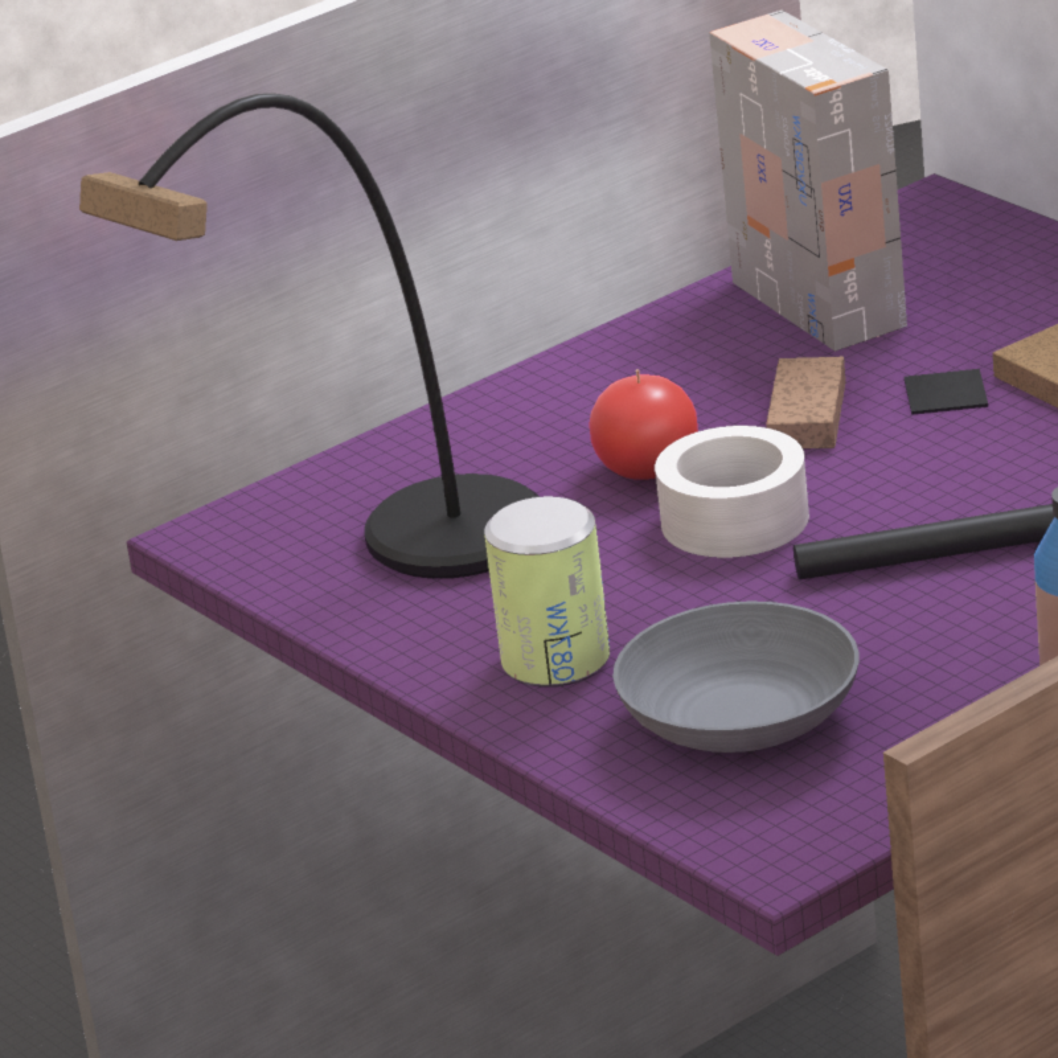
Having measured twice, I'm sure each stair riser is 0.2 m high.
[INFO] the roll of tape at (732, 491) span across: 0.1 m
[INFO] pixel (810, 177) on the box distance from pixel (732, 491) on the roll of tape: 0.3 m
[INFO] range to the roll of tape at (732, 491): 2.9 m
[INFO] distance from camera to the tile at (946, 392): 3.1 m
